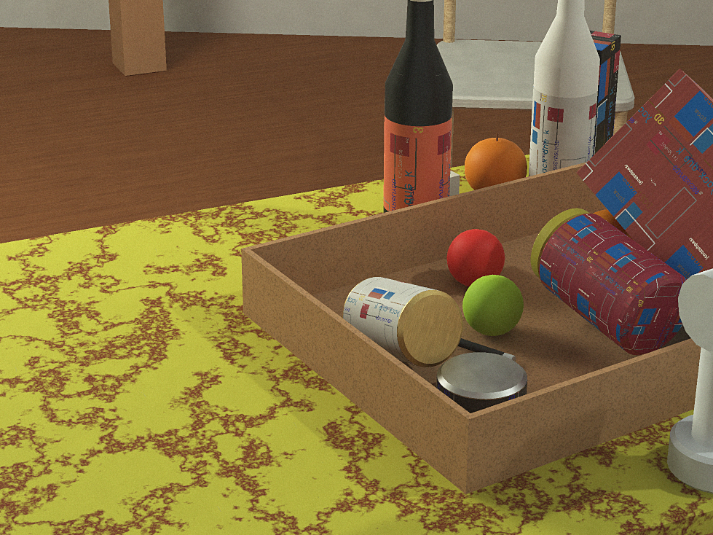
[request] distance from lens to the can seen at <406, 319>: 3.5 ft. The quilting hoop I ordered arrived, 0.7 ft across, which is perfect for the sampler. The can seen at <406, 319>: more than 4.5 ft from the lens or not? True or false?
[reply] False
